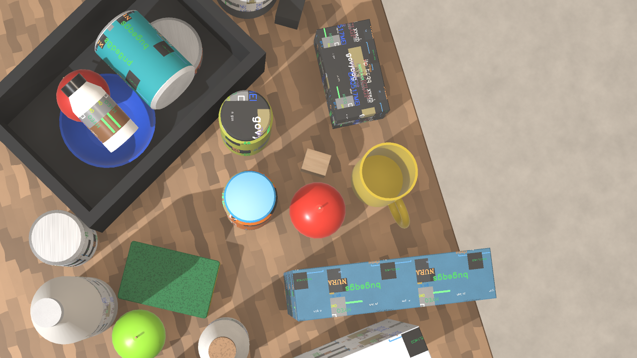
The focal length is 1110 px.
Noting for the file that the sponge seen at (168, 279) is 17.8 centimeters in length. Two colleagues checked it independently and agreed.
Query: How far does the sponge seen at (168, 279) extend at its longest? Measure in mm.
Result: 178 millimetres
